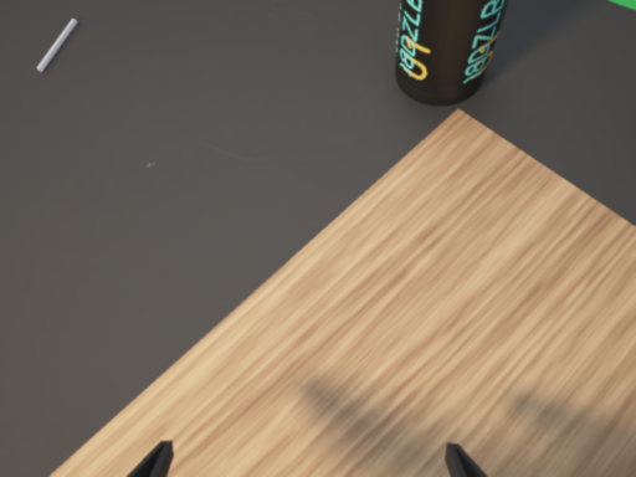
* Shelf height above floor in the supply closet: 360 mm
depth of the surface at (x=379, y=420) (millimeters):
173
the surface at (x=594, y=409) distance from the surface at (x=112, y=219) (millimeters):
229
